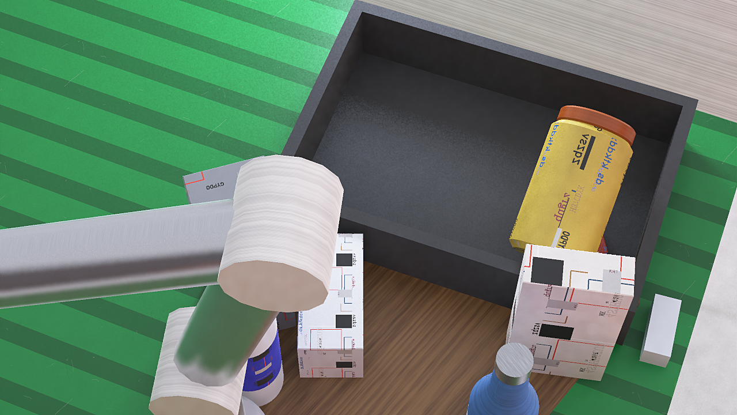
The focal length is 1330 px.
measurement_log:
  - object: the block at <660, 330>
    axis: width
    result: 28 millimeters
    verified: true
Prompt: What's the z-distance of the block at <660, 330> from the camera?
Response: 1287 millimeters

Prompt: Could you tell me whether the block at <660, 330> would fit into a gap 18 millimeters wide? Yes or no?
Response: No

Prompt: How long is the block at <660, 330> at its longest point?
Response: 68 millimeters

